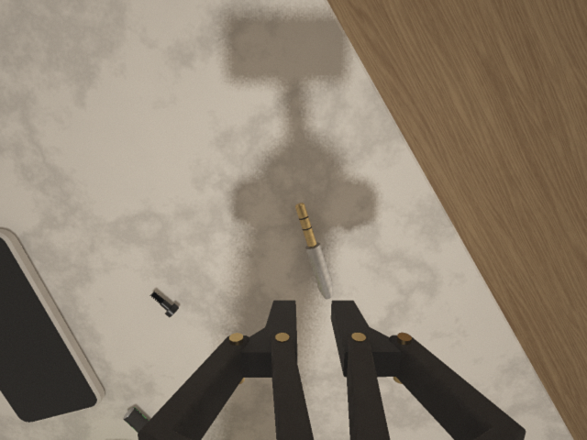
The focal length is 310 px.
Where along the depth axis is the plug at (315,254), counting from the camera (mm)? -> Close to 205 mm.
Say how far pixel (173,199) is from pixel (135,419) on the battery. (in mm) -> My estimate is 180 mm.
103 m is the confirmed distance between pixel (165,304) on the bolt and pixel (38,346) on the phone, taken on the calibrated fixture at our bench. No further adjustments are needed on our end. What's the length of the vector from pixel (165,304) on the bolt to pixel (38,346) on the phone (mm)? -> That 103 m doesn't fit this picture. I'd estimate 103 mm.
